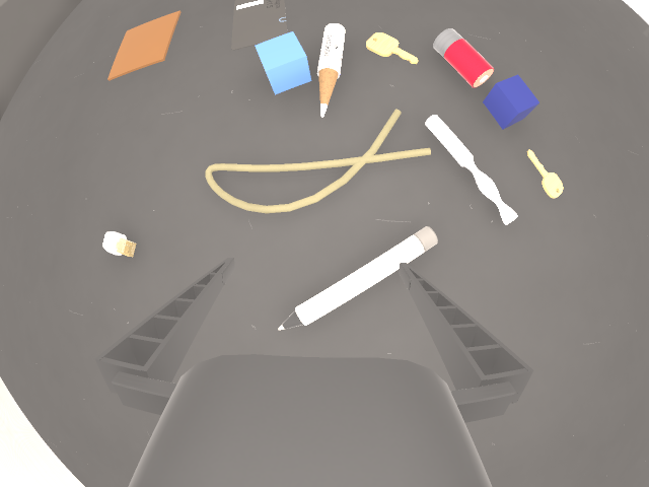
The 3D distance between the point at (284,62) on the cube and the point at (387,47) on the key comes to 95 millimetres.
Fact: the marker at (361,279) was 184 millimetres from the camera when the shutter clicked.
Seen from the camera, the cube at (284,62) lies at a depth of 187 millimetres.
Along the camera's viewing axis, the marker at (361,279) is 184 millimetres out.
